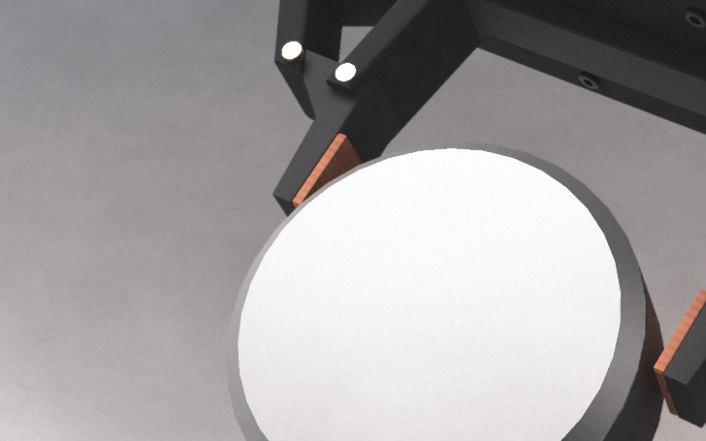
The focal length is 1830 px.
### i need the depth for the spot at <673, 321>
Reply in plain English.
I'd estimate 31.6 inches.

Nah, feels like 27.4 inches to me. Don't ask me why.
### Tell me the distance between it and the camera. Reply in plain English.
It's roughly 31.6 inches from the lens.

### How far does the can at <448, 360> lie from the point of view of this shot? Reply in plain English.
I'd say 13.8 inches.

